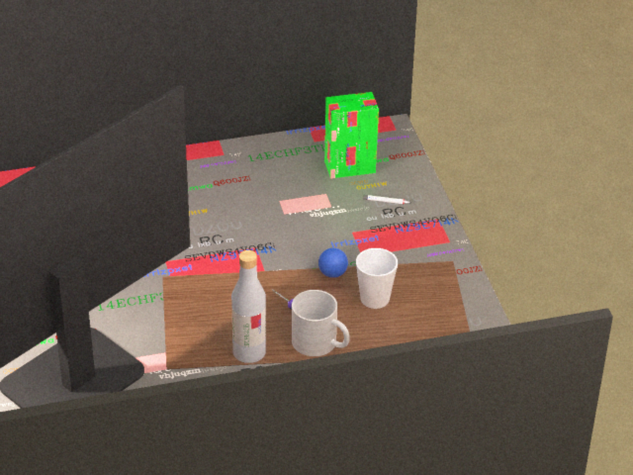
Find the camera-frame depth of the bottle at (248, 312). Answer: 3 m
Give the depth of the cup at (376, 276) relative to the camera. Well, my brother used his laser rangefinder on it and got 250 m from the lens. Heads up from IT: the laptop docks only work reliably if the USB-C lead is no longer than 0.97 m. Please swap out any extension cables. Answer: 250 m can't be right. It looks like about 3.13 m.
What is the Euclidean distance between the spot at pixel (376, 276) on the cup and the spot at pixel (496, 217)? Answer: 1.66 m
